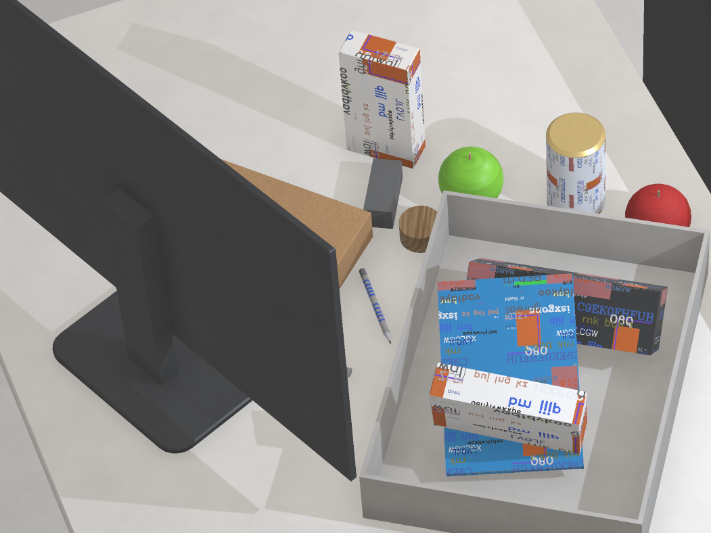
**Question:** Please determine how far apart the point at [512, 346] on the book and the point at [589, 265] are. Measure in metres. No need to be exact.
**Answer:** My estimate is 0.2 m.

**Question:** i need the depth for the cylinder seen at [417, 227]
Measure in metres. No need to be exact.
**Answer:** The cylinder seen at [417, 227] sits about 3.9 m away.

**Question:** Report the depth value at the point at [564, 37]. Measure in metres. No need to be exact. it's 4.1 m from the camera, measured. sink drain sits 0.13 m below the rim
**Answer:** It's 4.1 m, as stated.

